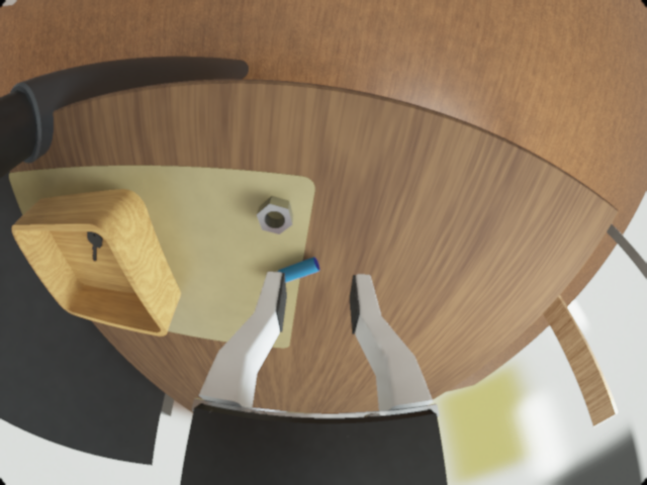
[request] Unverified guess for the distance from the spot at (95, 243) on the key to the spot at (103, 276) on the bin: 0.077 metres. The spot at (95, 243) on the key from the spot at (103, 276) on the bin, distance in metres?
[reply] 0.069
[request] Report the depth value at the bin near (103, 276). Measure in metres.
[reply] 0.241
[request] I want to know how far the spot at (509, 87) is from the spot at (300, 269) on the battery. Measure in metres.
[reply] 1.368
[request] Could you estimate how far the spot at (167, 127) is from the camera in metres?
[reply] 0.148
